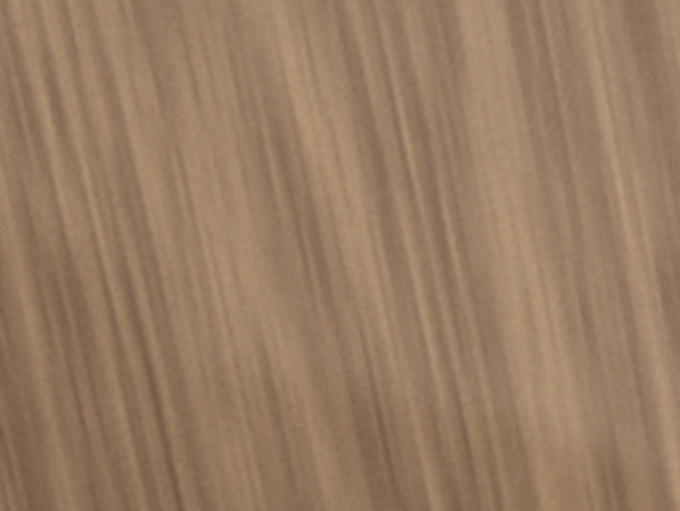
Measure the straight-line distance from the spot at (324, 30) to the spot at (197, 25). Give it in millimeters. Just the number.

11

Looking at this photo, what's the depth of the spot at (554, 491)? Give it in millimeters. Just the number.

124

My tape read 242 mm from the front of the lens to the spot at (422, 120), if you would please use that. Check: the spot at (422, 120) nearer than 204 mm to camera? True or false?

False.

